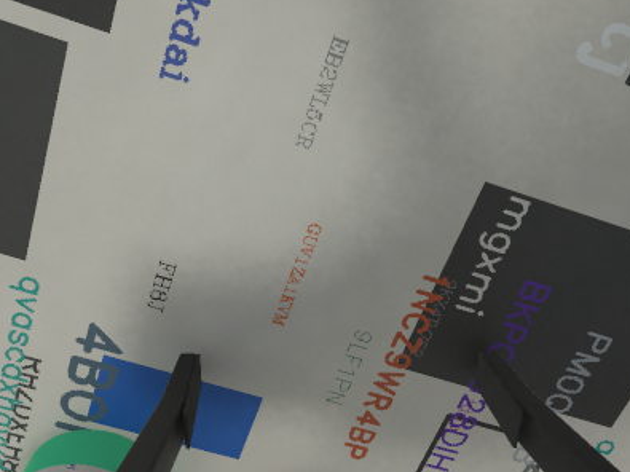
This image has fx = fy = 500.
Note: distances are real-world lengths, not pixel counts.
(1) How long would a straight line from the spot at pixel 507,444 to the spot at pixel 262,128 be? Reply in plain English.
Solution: The 3D distance between the spot at pixel 507,444 and the spot at pixel 262,128 comes to 14.1 centimetres.
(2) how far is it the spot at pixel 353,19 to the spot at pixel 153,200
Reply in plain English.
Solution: The straight-line distance between the spot at pixel 353,19 and the spot at pixel 153,200 is 7.5 centimetres.
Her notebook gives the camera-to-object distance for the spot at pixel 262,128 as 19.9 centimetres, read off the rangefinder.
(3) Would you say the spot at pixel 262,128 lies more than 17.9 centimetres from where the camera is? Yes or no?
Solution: Yes
